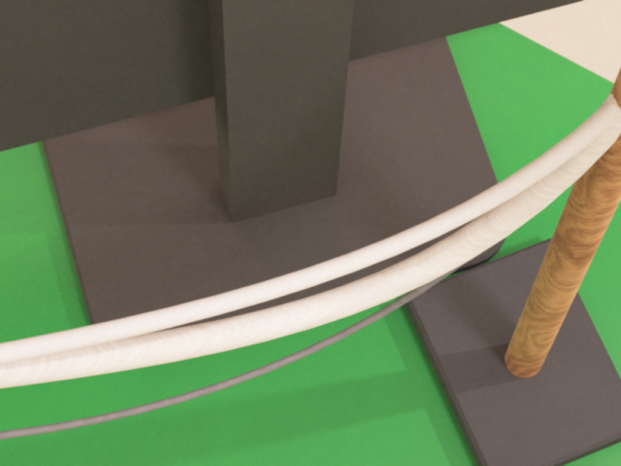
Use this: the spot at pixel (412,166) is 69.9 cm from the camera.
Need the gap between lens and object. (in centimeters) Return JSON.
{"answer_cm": 69.9}
